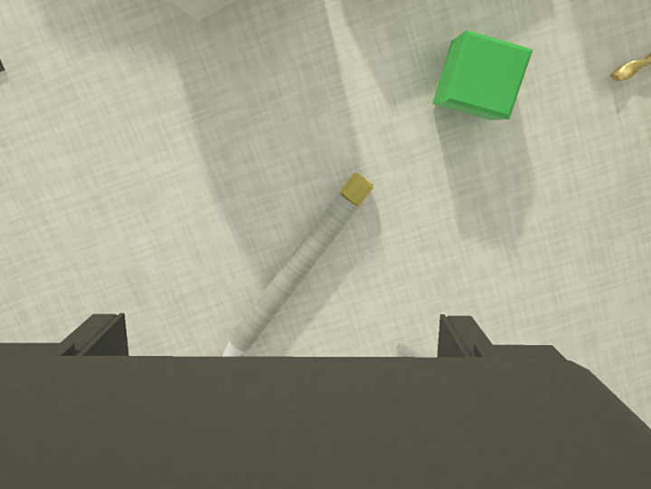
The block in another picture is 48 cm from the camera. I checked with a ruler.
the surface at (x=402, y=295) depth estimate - 23 cm
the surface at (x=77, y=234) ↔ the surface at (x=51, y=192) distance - 2 cm
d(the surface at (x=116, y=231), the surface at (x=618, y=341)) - 24 cm
